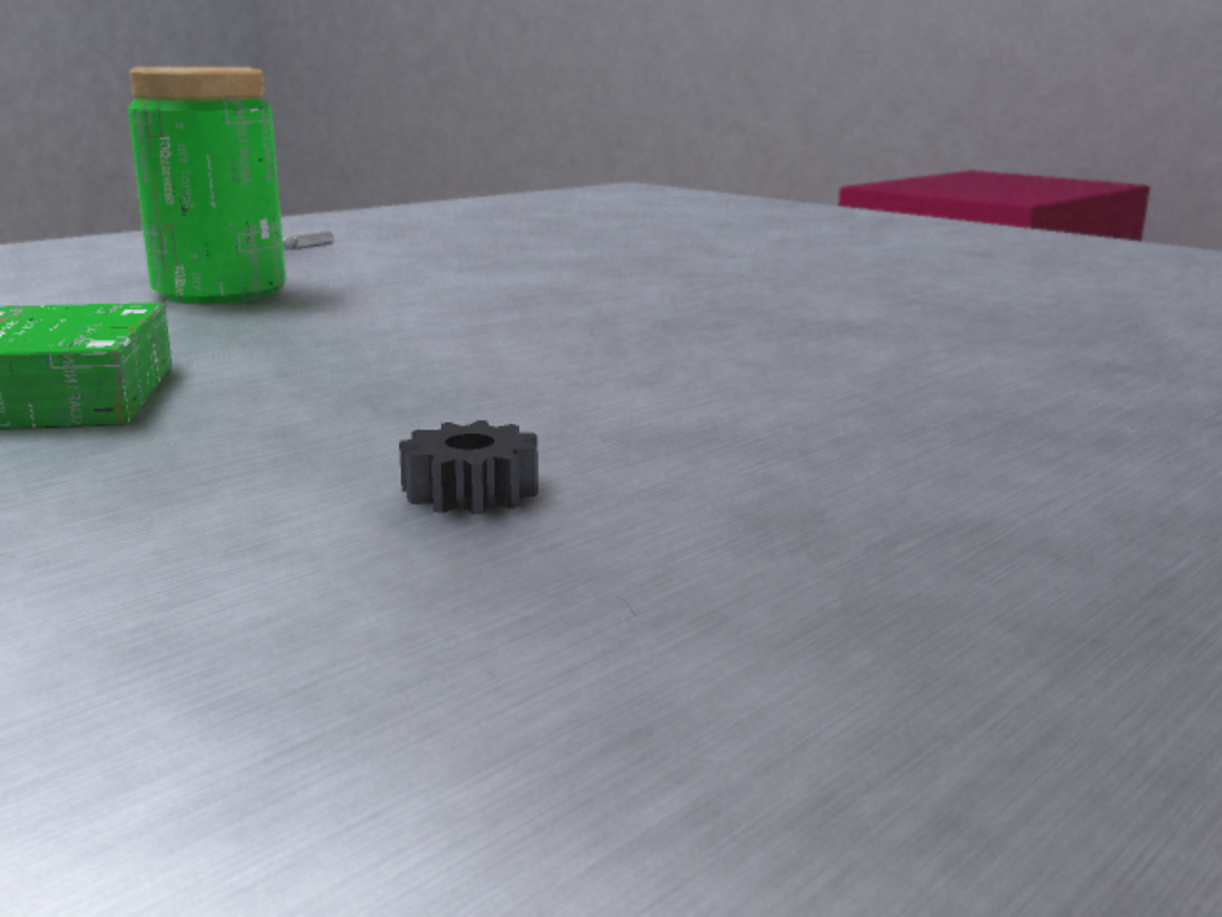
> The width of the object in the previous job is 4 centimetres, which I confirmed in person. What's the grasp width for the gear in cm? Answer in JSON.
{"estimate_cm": 4}
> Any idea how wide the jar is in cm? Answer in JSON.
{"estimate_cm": 7}
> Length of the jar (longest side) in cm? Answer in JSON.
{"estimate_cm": 12}
